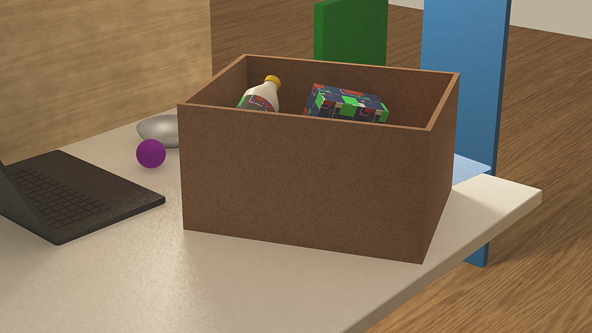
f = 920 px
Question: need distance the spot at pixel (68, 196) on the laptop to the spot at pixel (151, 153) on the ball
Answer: ~19 cm

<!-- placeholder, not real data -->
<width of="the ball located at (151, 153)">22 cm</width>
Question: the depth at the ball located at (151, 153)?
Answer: ~174 cm

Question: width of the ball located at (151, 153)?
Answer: ~5 cm

